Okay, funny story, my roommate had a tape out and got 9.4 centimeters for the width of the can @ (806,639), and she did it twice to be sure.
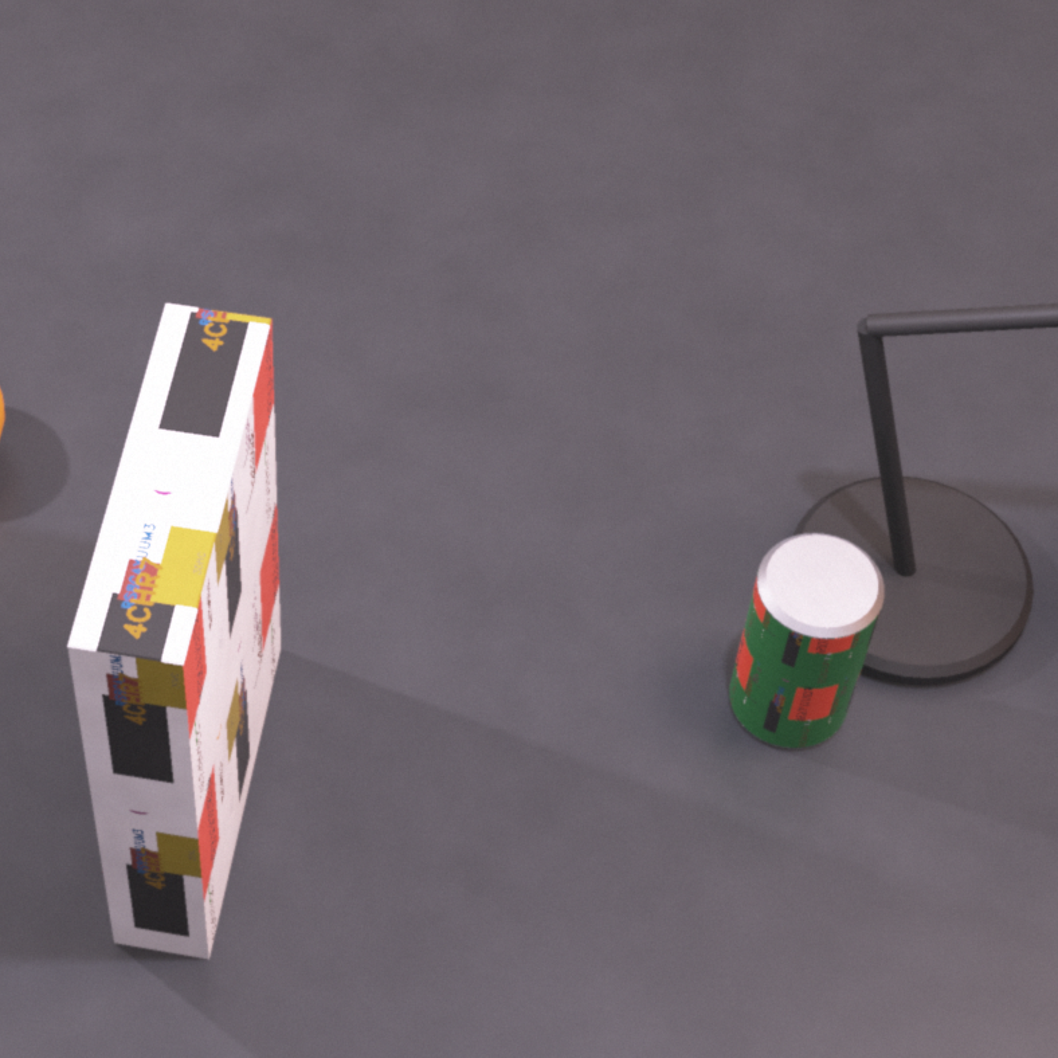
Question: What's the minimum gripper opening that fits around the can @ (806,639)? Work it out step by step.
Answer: Actual size = 9.4 cm (your figure)
So the width is 9.4 cm.
